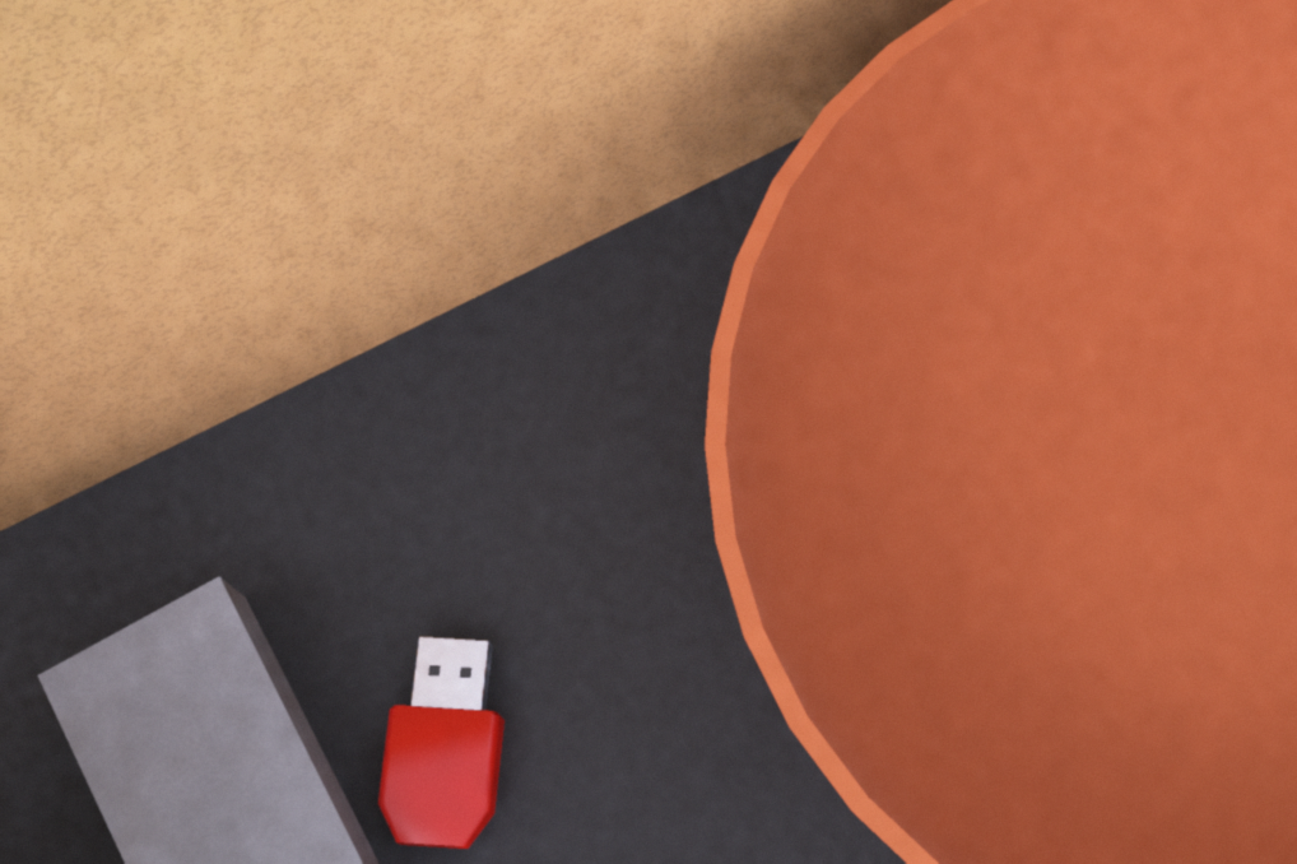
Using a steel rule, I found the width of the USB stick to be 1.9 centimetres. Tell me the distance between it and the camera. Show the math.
Physical span = 1.9 cm (as stated)
Opposite edges: (386, 736), (501, 748)
Span in the image = sqrt((501 - 386)**2 + (748 - 736)**2) = 116 px
Focal length ~ 2160 px
Distance = focal length * physical span / span in the image = 2160 * 1.9 / 116 = 35.4 cm
